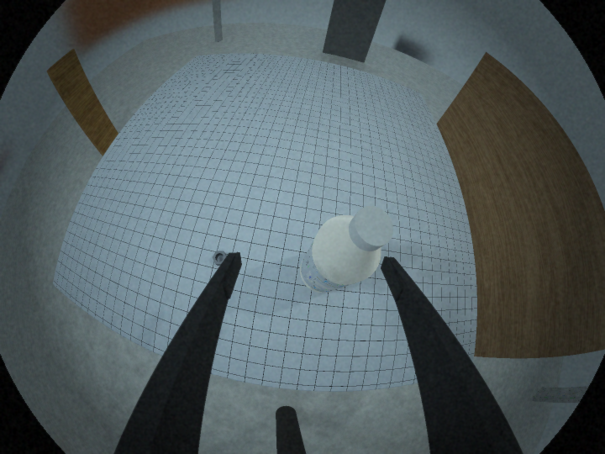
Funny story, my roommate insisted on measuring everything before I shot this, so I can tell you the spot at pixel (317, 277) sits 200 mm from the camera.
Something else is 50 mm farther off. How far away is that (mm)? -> 250 mm
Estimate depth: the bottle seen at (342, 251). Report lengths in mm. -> 150 mm
